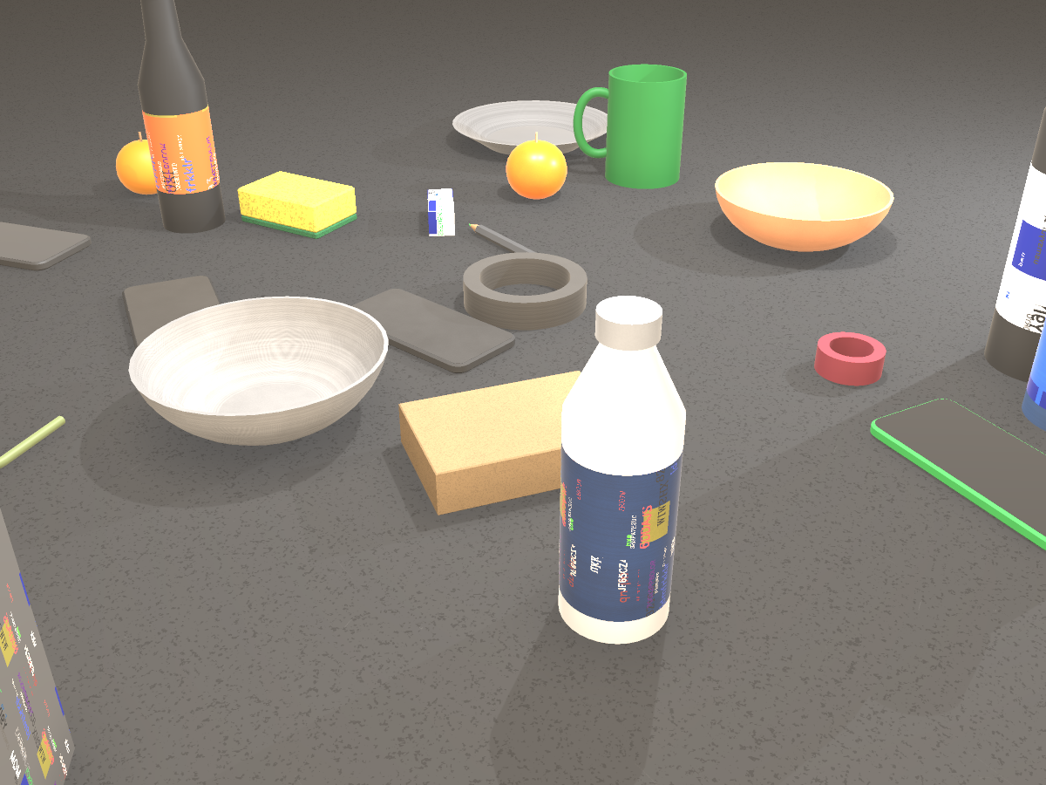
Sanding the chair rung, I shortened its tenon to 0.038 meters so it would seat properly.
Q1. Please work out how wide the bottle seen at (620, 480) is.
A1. 0.057 meters

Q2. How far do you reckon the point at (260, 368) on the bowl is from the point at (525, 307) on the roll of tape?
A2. 0.21 meters

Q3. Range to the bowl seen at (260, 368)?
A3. 0.771 meters

